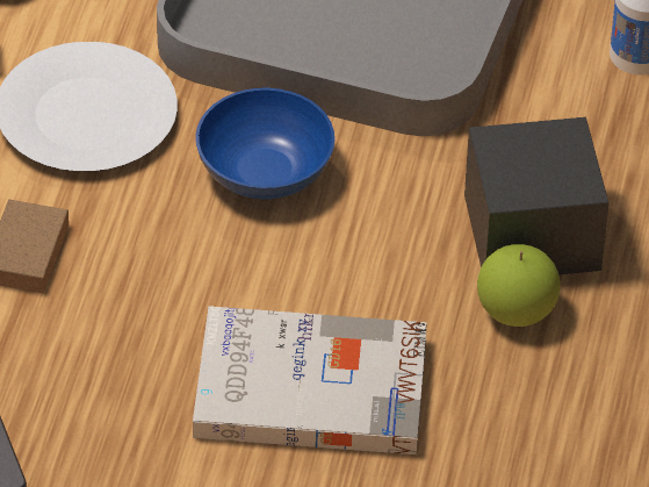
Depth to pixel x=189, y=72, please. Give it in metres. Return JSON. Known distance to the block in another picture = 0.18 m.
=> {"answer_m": 3.53}
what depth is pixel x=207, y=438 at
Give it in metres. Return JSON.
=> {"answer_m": 3.24}
